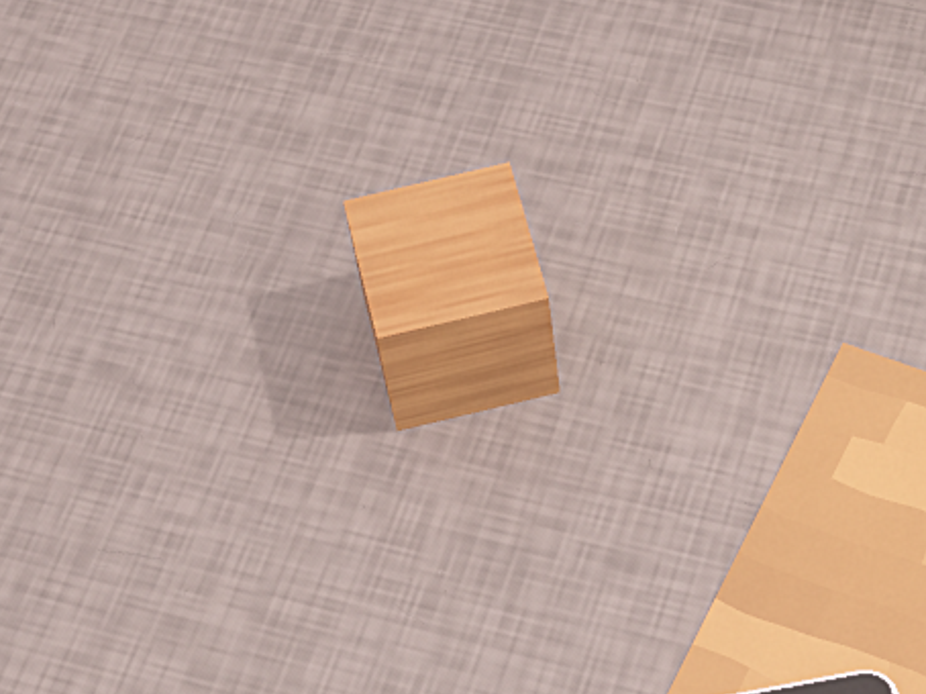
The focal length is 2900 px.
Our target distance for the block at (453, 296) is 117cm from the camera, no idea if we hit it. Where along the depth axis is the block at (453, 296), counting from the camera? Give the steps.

Real span: about 5.9 cm
Endpoints: (370, 316), (541, 275)
Apparent span = sqrt((541 - 370)^2 + (316 - 275)^2) = 176 px
Distance = focal length * real span / apparent span = 2900 * 5.9 / 176 = 97.2 cm
